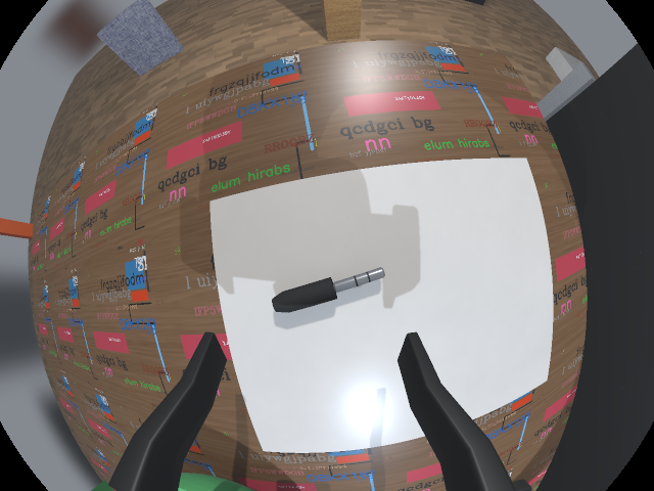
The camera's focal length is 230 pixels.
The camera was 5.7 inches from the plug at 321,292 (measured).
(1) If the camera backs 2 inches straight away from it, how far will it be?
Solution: 7.7 inches
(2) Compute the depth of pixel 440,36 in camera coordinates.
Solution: 48.2 inches
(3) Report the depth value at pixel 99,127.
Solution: 56.3 inches
